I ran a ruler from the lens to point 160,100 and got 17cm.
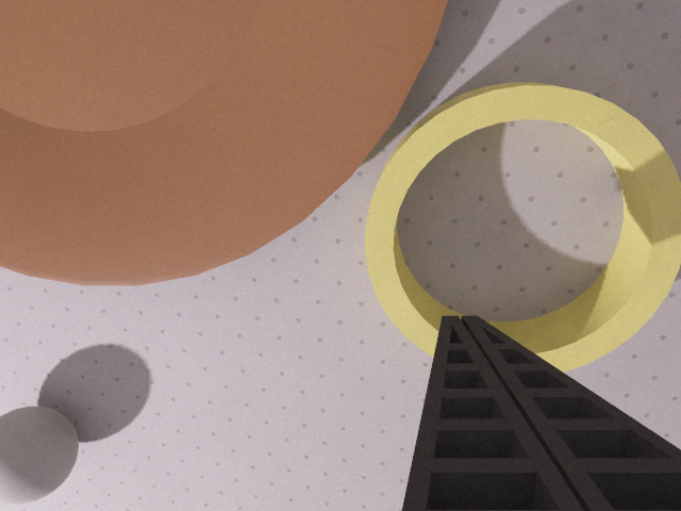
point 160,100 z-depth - 17cm
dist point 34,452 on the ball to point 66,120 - 12.4cm
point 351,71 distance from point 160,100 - 6.5cm
